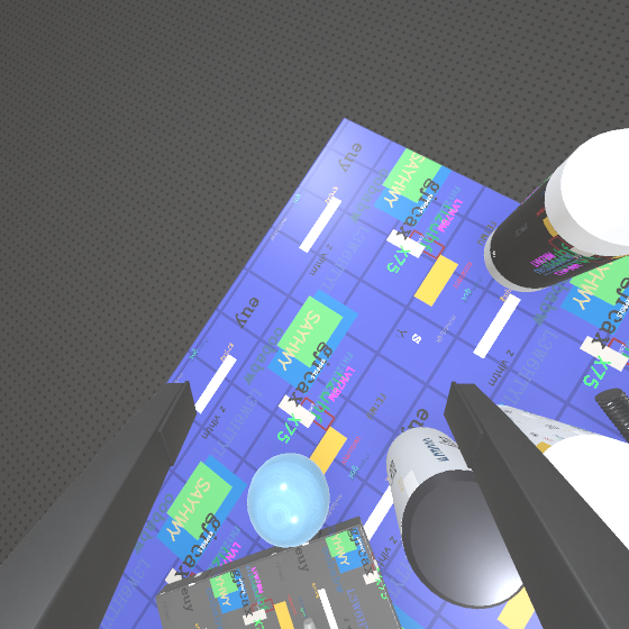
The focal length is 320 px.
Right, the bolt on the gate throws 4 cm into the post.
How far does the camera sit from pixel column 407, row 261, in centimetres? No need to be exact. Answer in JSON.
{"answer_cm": 31}
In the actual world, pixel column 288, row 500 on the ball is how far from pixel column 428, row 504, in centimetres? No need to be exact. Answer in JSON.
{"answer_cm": 11}
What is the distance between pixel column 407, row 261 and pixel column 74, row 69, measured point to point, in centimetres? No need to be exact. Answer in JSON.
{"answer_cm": 177}
